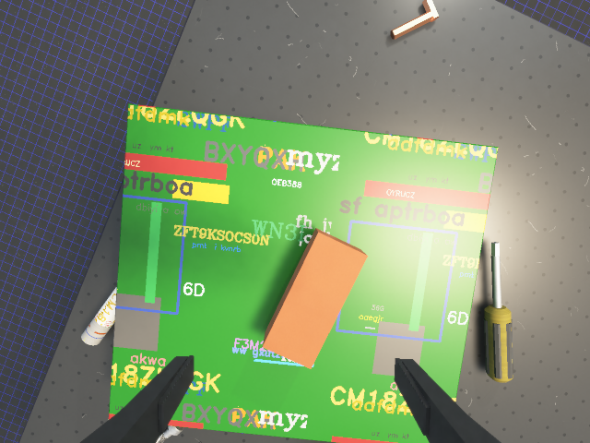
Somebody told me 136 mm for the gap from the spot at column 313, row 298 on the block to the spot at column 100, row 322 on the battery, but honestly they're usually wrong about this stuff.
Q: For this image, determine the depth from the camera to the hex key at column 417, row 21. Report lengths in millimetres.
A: Roughly 236 mm.
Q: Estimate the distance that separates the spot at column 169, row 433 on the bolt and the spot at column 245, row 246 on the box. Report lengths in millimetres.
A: Close to 173 mm.
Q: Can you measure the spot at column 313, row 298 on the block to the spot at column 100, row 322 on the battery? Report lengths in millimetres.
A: Around 167 mm, point to point.
